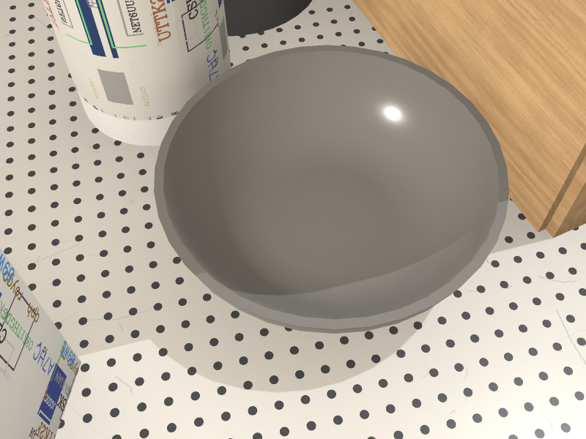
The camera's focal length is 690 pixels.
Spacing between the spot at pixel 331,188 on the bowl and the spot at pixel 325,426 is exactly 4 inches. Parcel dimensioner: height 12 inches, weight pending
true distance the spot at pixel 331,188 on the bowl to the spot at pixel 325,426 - 4 inches
